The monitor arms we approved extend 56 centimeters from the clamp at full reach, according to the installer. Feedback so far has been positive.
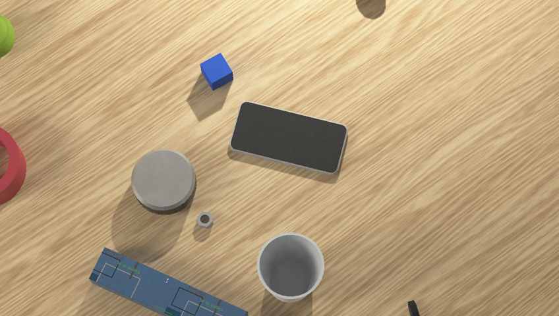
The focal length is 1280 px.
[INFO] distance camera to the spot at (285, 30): 178 centimeters
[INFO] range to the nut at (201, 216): 170 centimeters
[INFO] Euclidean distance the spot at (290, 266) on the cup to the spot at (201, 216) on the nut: 14 centimeters
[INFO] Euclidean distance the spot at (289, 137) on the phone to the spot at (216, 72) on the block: 13 centimeters
